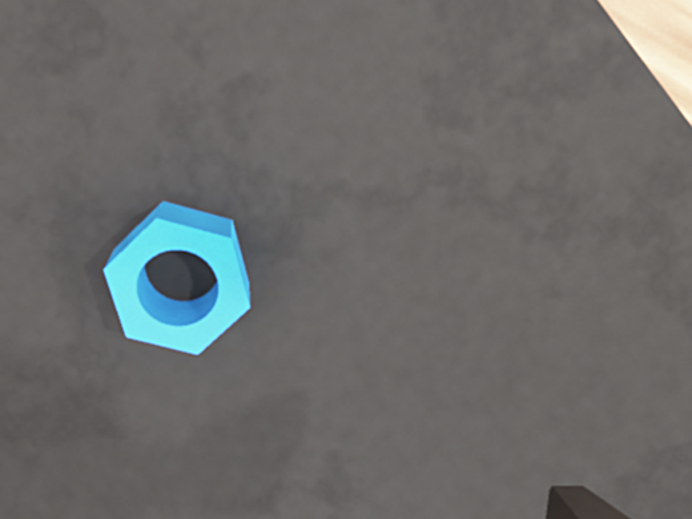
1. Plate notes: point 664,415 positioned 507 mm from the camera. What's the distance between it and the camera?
The stated value is 507 mm.
